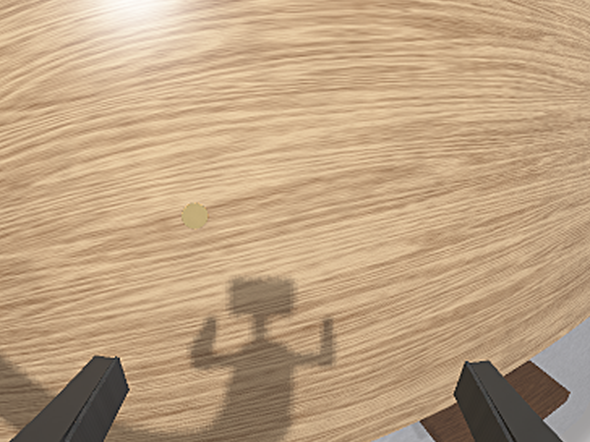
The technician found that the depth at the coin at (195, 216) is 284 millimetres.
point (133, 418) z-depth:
324 millimetres
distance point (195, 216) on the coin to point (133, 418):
241 millimetres
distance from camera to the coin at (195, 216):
284 millimetres
